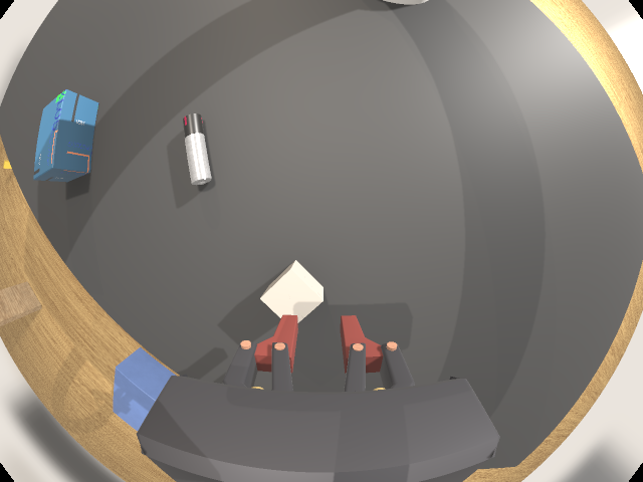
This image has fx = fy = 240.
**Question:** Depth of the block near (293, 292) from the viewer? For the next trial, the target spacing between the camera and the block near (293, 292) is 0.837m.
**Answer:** 0.136m

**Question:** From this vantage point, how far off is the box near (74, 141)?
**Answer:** 0.124m

